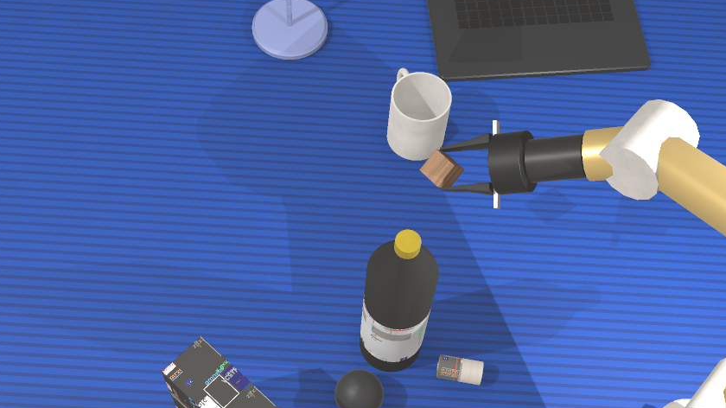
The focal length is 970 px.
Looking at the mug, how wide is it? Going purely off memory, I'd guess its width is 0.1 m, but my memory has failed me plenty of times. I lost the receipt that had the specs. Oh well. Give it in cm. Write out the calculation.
Distance: about 144.4 cm
Edge pixels: (389, 110), (446, 121)
Size in pixels = sqrt((446 - 389)^2 + (121 - 110)^2) = 58 px
Physical size = distance * size in pixels / focal length = 144.4 * 58 / 970 = 8.6 cm
